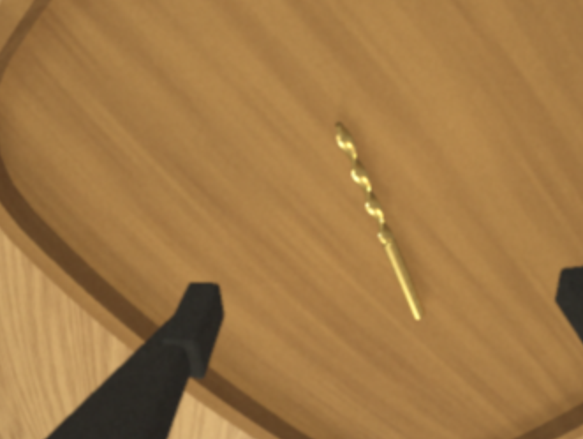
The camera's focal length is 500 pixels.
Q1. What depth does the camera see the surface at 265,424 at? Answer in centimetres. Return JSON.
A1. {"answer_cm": 16.6}

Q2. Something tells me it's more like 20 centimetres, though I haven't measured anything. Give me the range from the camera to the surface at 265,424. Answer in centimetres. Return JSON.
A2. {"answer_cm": 16.6}

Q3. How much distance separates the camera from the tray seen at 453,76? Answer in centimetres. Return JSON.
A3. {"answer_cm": 10.4}

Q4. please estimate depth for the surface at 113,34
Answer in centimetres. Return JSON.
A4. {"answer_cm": 11}

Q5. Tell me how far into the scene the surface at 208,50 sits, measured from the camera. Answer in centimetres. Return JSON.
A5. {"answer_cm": 10.9}

